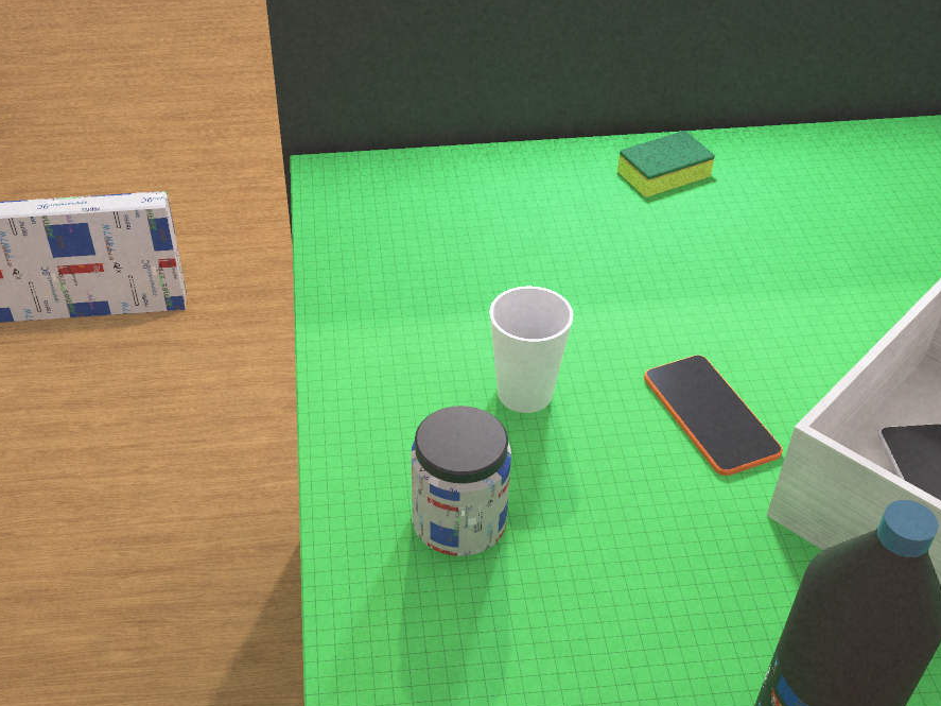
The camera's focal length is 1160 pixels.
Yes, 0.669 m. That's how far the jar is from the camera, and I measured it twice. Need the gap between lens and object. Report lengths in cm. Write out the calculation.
Depth = 66.9 cm (given)
There's nothing to calculate: the depth is 66.9 cm.
